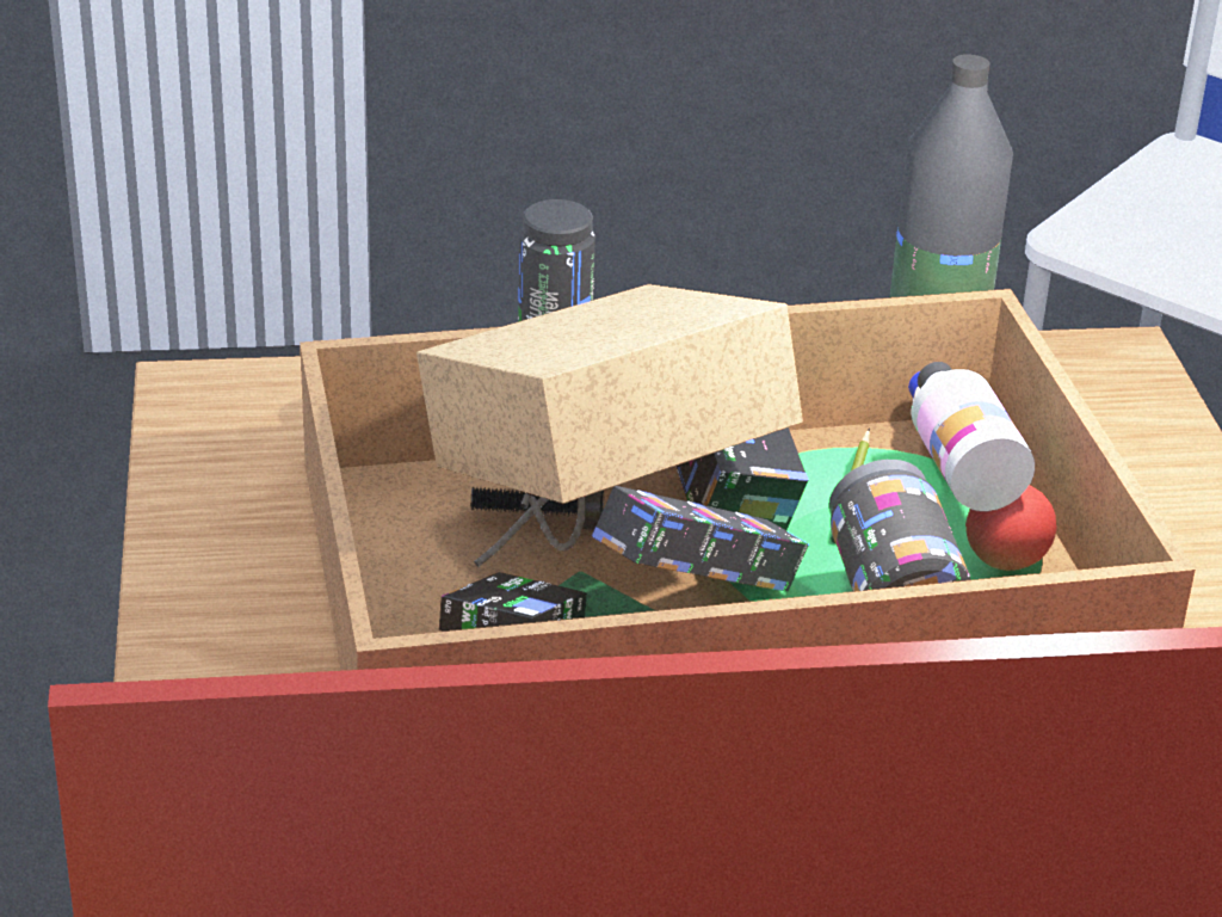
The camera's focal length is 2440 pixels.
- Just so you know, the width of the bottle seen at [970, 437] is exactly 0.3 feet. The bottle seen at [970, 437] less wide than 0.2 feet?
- no
